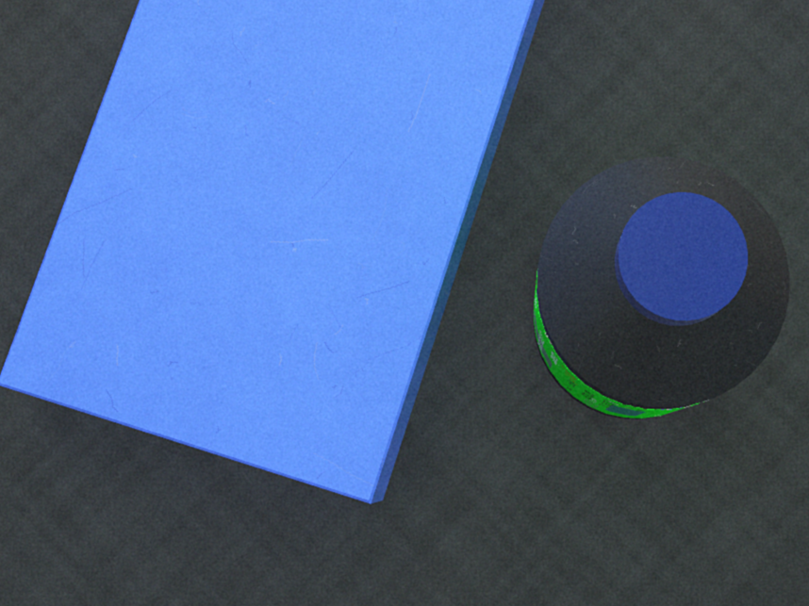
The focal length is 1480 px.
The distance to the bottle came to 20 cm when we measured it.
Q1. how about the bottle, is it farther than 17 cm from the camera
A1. yes

